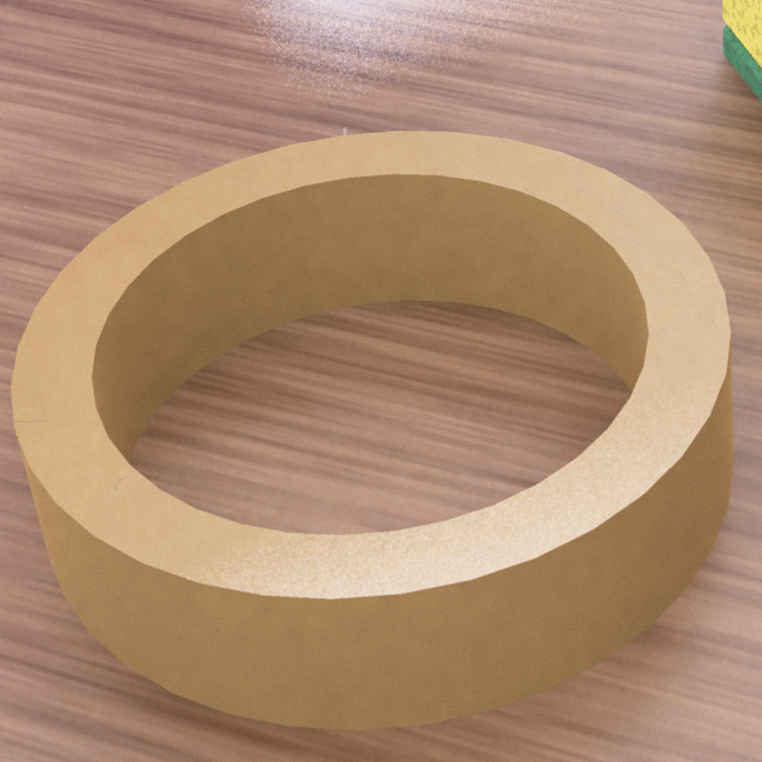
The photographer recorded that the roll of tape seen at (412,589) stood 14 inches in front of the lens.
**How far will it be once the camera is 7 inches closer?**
7 inches.

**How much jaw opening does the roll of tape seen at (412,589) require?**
4.3 inches.

